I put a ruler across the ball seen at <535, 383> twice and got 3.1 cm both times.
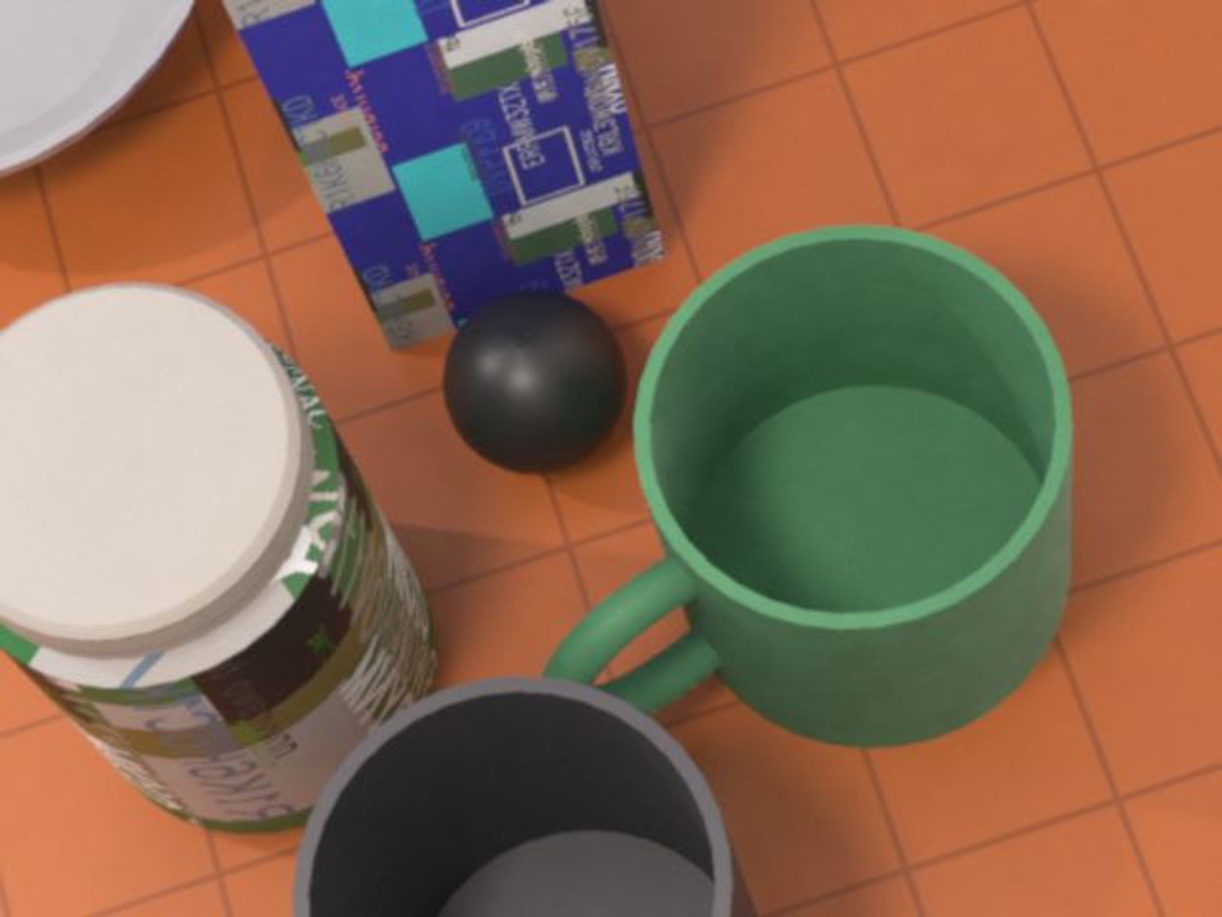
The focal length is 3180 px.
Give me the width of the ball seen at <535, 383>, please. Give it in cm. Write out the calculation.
Physical span: about 3.1 cm (as stated)
There's nothing to calculate: the width is 3.1 cm.
